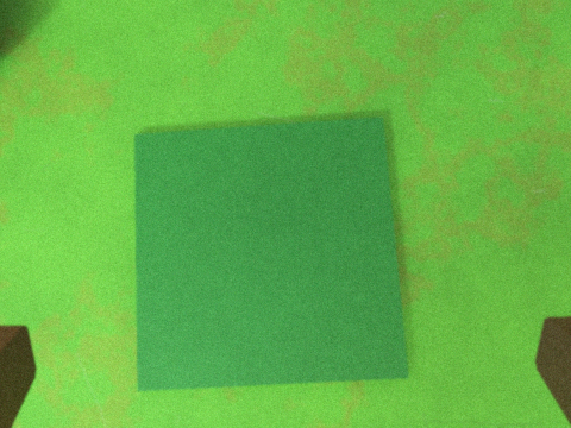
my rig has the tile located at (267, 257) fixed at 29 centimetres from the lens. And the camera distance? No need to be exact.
29 centimetres
